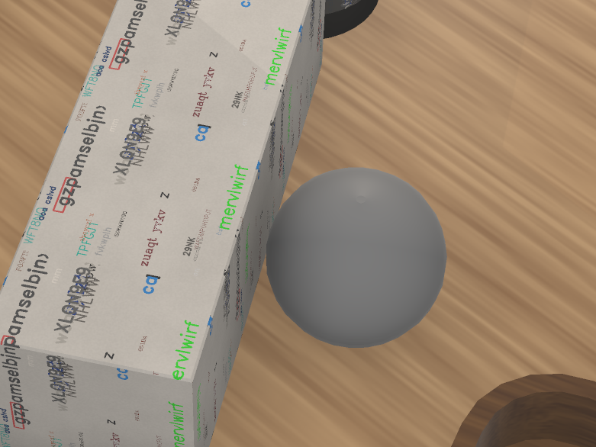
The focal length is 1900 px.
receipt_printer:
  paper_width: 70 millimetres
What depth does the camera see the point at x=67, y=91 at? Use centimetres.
79.5 cm
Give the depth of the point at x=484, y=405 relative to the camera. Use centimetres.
66.1 cm
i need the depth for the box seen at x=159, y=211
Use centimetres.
66.4 cm
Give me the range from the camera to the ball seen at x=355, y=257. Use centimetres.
66.8 cm
